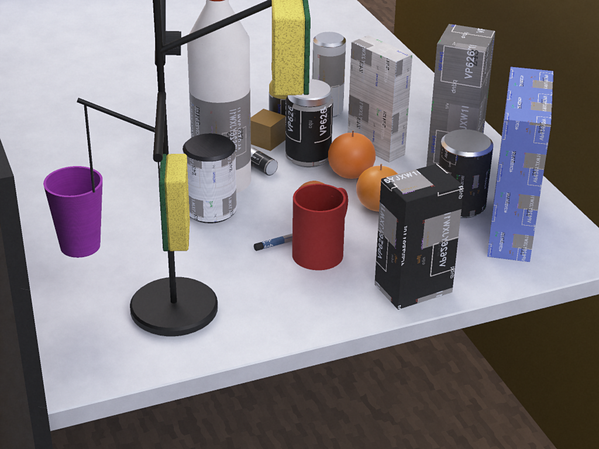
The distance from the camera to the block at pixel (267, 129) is 1.84 meters.
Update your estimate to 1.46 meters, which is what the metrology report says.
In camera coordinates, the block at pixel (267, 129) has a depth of 1.46 meters.
